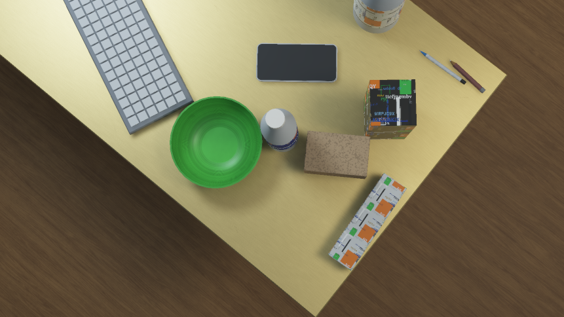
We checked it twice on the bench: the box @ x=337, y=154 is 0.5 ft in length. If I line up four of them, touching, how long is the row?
Going by the figure you gave, it's 2 ft.
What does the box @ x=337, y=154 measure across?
0.3 ft
